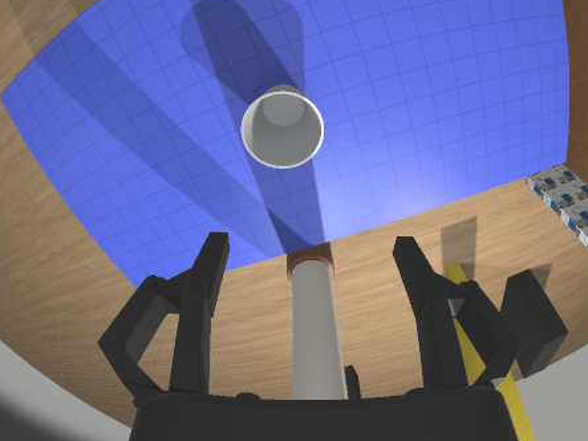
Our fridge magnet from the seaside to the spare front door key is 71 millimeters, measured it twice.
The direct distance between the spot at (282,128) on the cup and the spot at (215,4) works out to 195 millimeters.
